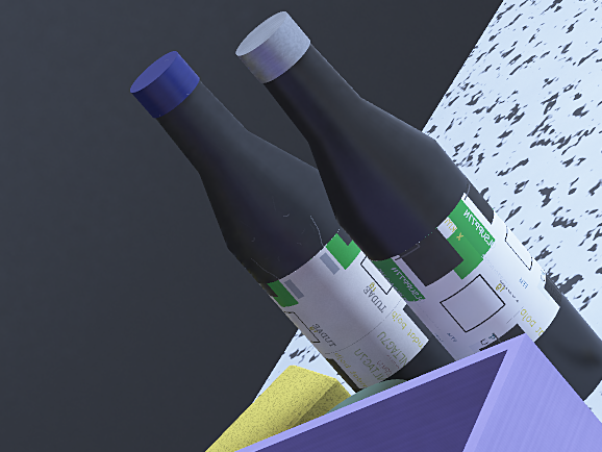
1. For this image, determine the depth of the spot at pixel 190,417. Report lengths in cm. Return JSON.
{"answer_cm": 175.8}
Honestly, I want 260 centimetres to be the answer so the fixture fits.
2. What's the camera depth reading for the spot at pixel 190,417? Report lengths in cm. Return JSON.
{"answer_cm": 175.8}
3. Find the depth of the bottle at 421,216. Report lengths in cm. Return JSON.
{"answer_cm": 111.9}
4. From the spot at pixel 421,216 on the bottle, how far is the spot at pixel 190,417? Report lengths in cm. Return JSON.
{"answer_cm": 66.8}
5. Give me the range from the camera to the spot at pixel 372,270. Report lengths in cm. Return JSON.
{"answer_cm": 121.5}
